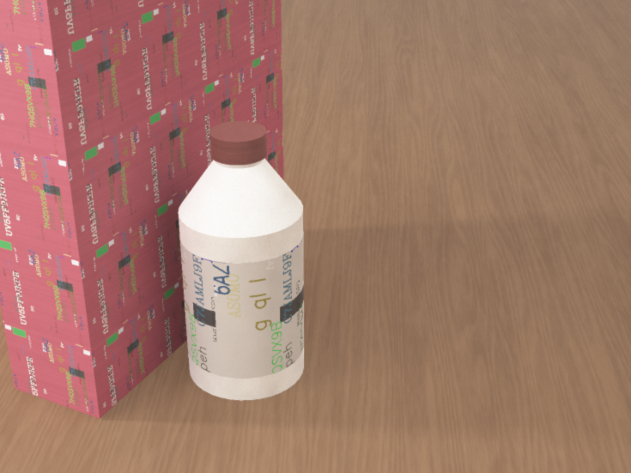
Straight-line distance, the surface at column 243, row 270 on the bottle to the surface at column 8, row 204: 0.12 meters.
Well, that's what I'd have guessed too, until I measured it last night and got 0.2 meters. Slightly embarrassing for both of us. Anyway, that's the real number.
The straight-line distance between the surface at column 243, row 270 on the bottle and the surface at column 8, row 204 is 0.2 meters.
